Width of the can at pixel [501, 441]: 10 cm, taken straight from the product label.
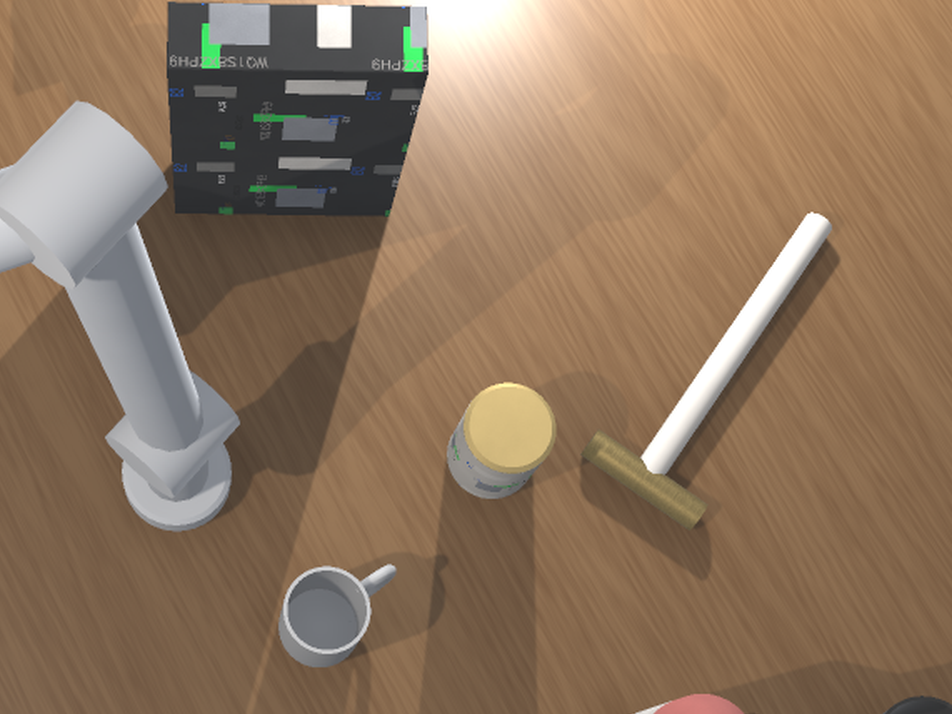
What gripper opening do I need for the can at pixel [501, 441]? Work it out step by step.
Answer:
Actual span = 10.0 cm (given)
No estimate is needed, so the answer is 10.0 cm.
